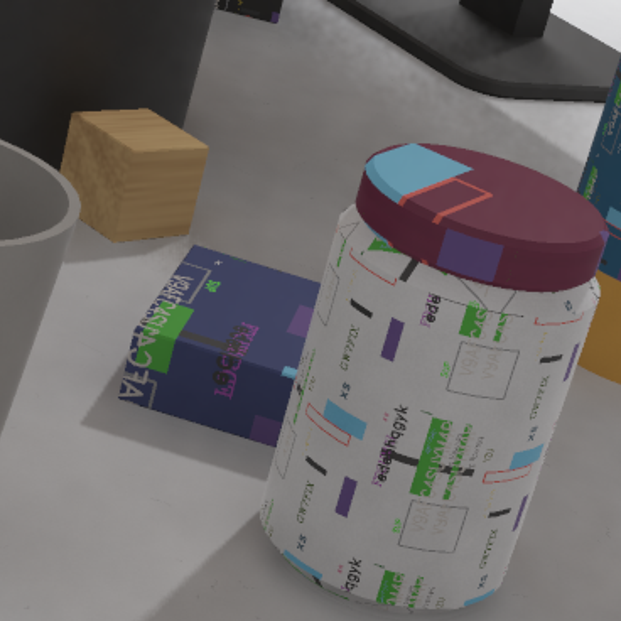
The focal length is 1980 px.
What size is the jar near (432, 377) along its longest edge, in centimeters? 13.8
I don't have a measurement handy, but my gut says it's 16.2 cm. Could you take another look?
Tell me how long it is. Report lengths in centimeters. 13.8
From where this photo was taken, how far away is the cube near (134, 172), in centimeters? 76.7
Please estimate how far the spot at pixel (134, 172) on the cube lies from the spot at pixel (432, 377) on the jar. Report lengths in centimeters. 26
